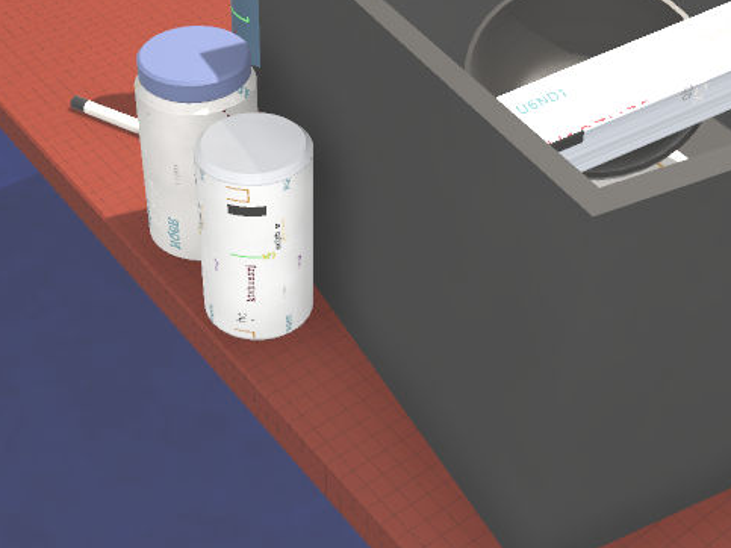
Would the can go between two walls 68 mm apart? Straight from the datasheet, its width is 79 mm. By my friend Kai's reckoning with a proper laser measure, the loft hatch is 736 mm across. No
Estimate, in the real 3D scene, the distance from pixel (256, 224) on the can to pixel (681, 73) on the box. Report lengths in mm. 291
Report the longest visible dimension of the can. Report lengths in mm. 165
